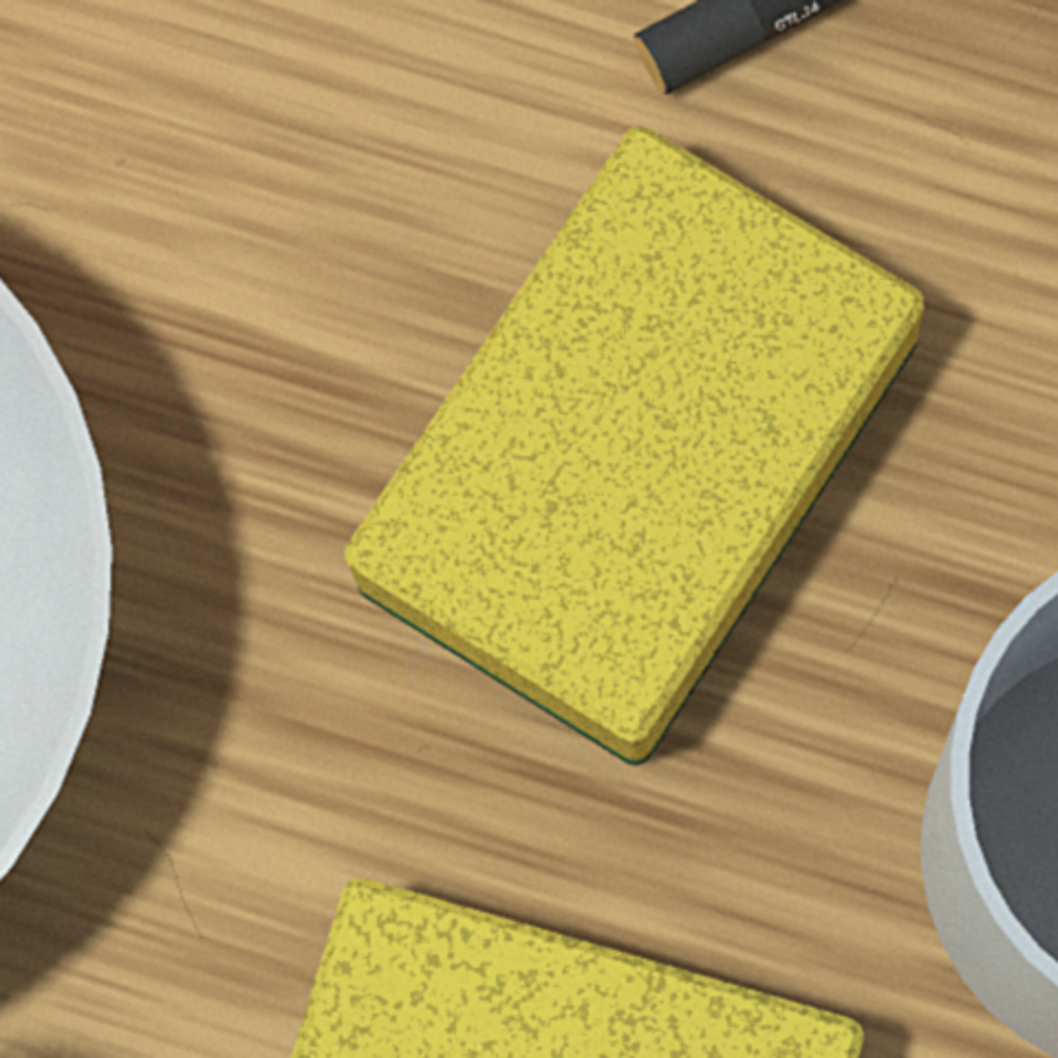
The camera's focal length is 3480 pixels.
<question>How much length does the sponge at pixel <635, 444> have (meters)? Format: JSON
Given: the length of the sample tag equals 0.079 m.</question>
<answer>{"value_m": 0.108}</answer>
